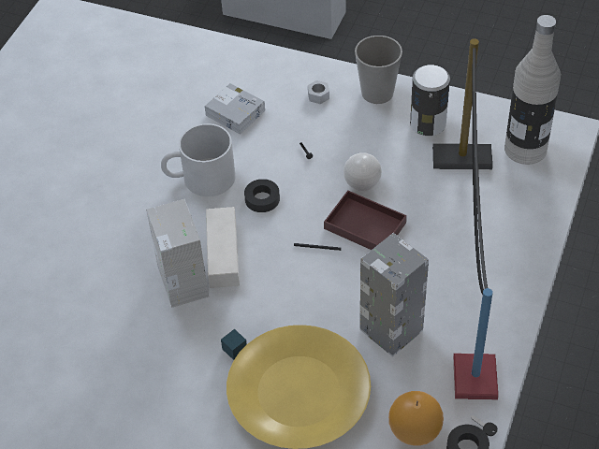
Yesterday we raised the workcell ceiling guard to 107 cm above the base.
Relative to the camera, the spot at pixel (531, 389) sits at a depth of 280 cm.
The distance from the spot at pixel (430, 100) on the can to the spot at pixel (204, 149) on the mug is 41 cm.
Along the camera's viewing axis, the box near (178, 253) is 187 cm out.
